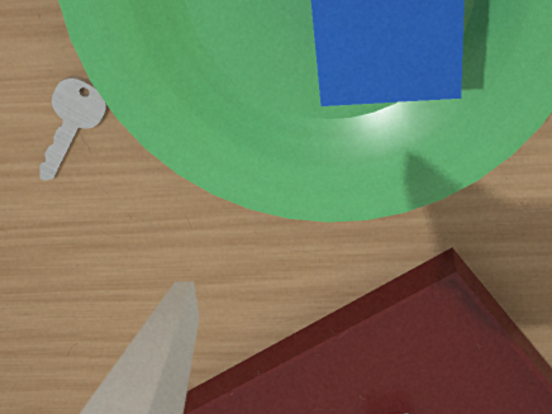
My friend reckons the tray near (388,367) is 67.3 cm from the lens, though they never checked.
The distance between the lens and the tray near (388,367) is 35.2 cm.
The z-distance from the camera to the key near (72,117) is 29.1 cm.
